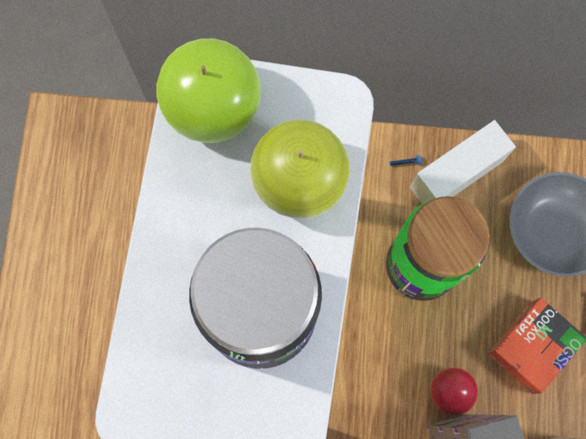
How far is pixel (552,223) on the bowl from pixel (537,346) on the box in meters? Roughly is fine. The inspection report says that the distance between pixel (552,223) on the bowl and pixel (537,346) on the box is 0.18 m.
You said it's 0.18 m.
